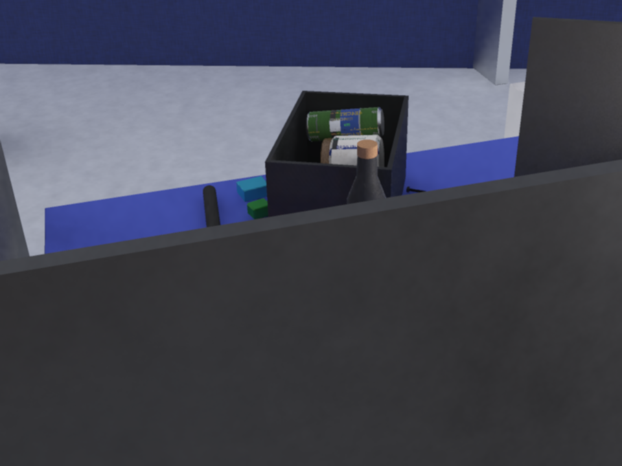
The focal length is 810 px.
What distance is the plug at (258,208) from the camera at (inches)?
57 inches
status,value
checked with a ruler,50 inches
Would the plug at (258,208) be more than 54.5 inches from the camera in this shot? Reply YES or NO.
NO
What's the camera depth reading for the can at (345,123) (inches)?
49 inches
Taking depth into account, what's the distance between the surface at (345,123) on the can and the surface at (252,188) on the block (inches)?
7.6 inches
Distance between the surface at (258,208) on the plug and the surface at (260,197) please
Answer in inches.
2.7 inches
